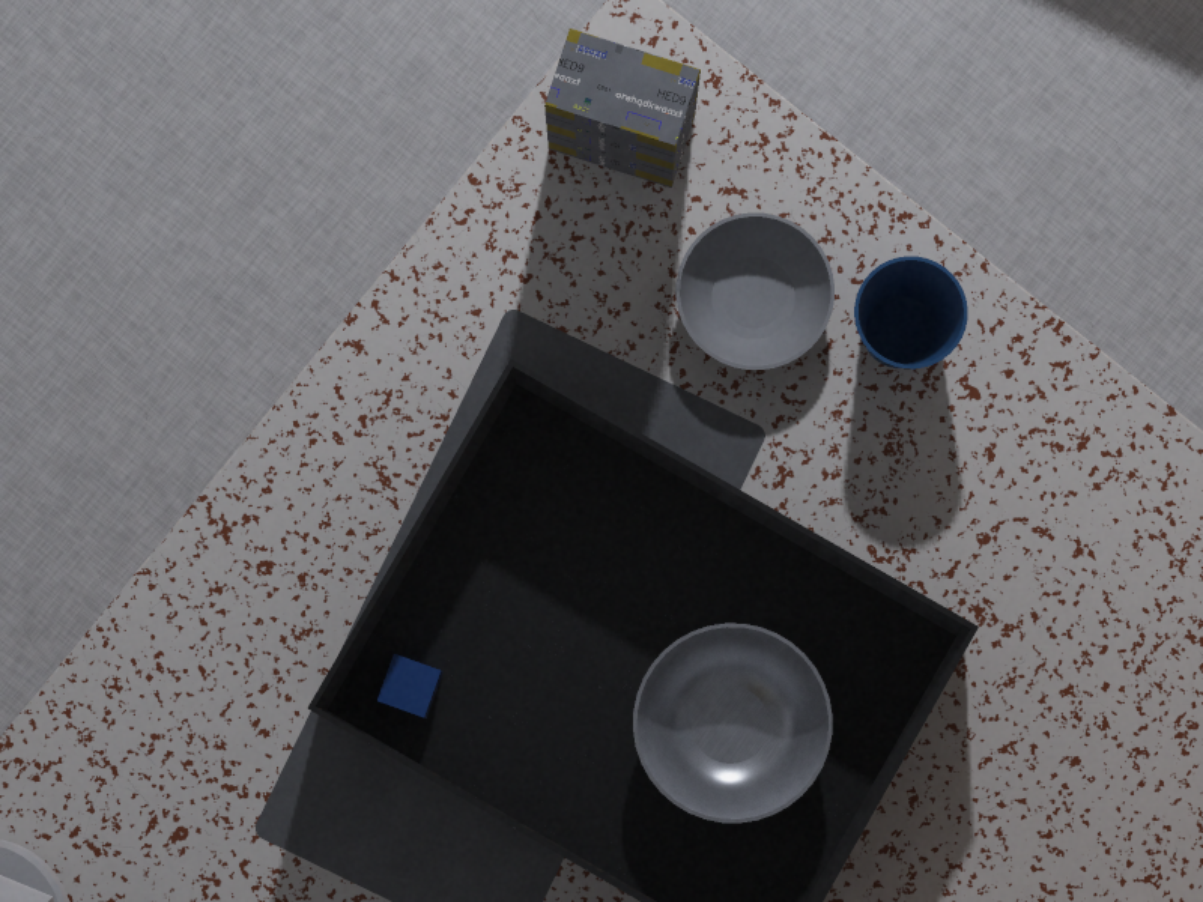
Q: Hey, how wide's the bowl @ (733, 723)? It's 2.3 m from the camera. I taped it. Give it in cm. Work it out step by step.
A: Depth ~ 230.0 cm (from the question)
Endpoints: (633, 723), (830, 723)
Apparent size = 830 - 633 = 197 px
Focal length ~ 3840 px
Actual size = depth * apparent size / focal length = 230.0 * 197 / 3840 = 11.8 cm
